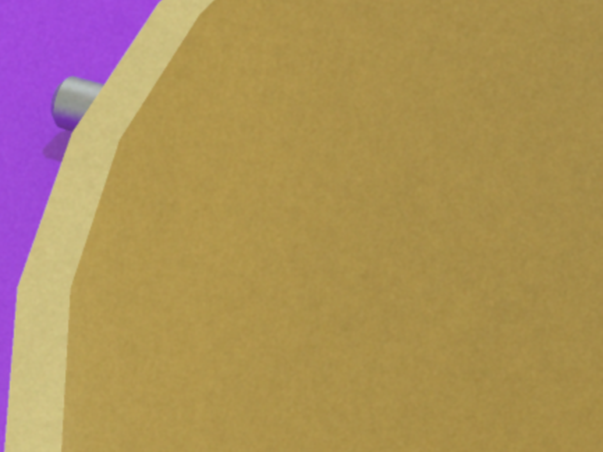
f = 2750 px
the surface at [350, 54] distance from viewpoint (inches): 7.8
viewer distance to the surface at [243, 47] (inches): 7.2
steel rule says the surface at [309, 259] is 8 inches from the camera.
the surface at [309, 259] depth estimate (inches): 8
